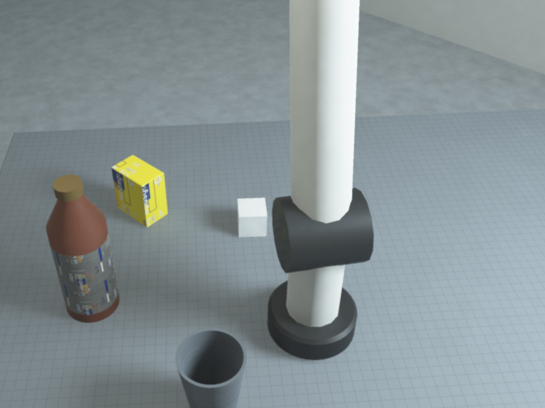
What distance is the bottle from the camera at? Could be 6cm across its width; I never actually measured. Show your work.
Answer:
Actual span ~ 6.3 cm
Edges: (53, 255), (109, 241)
Span in pixels = sqrt((109 - 53)**2 + (255 - 241)**2) = 58 px
Focal length ~ 640 px
Distance = focal length * actual span / span in pixels = 640 * 6.3 / 58 = 69.5 cm
